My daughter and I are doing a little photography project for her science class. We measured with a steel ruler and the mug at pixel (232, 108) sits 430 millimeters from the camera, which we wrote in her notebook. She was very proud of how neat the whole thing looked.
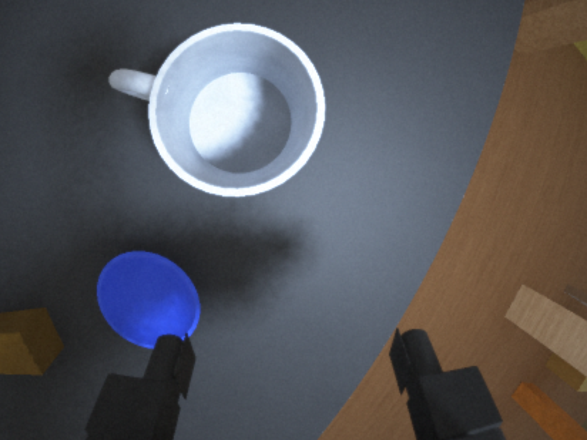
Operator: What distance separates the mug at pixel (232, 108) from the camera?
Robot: 430 millimeters
